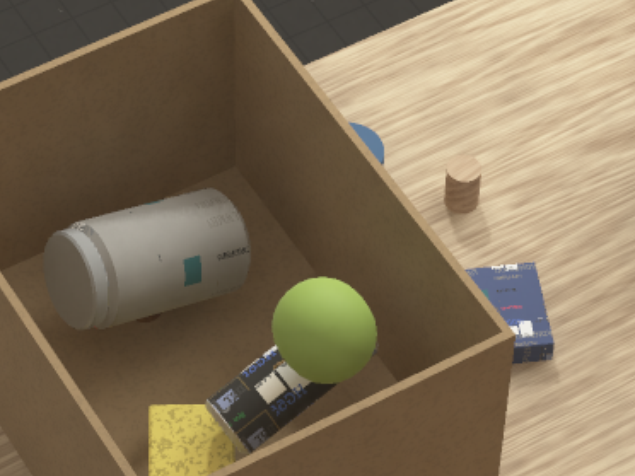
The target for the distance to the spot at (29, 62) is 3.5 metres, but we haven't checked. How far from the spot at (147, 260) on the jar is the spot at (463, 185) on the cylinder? ~0.3 metres
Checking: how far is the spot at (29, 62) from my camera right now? It's 3.7 metres away.
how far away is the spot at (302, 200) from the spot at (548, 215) Roughly 0.23 metres in a straight line.
